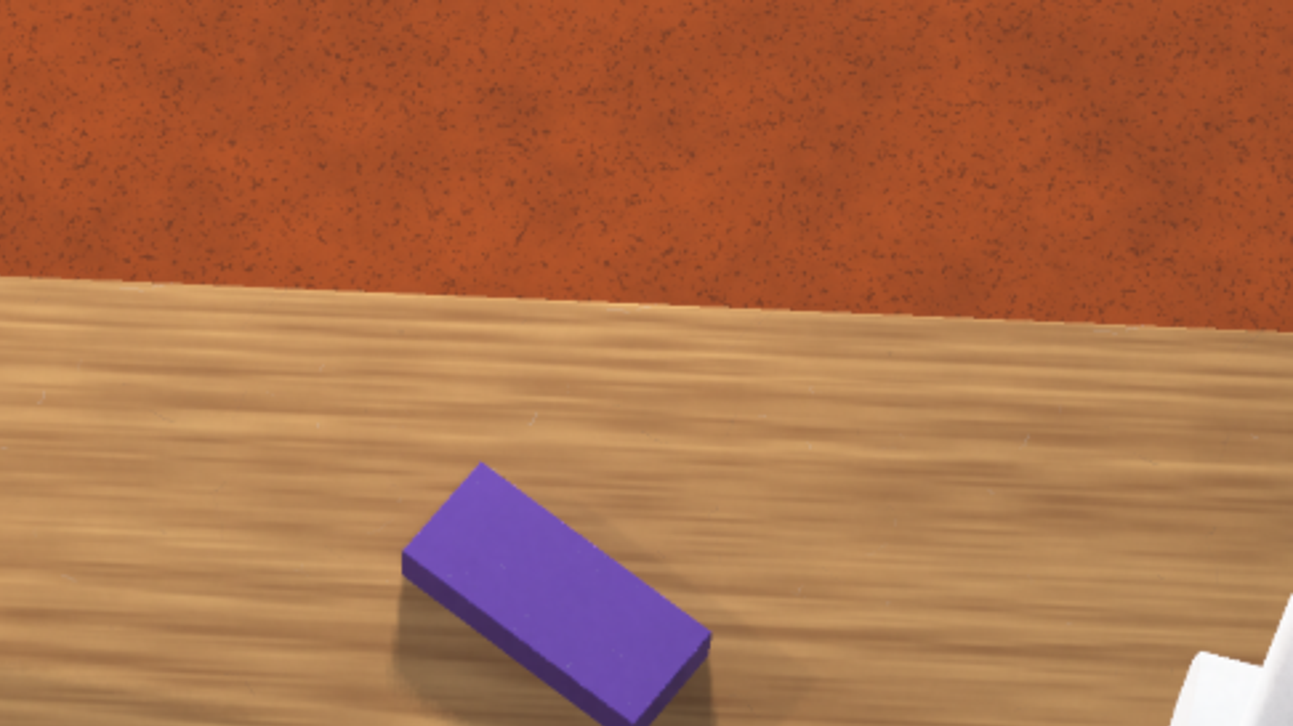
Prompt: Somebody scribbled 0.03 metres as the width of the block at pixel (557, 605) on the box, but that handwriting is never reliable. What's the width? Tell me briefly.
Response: About 0.05 metres across.

